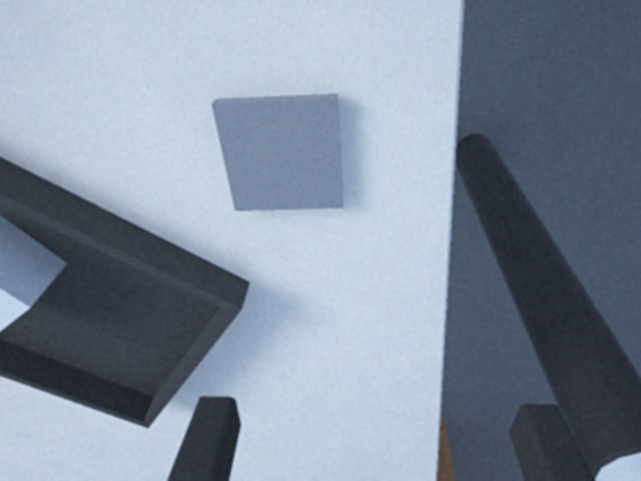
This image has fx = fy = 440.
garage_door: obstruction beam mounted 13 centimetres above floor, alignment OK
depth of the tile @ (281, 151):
24.4 centimetres.
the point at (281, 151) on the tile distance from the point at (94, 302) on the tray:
19.5 centimetres.
